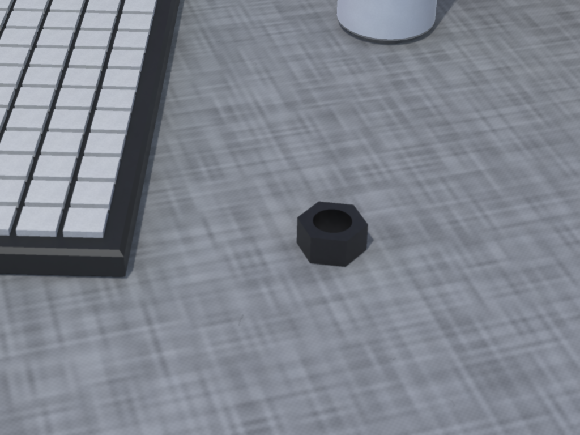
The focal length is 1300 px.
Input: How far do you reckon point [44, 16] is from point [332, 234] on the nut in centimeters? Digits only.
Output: 23.4
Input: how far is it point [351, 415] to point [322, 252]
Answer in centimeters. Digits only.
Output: 8.7
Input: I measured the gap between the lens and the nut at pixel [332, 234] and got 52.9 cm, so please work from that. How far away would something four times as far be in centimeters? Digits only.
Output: 211.6
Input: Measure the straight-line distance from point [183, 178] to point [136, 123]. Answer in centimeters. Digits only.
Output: 3.6
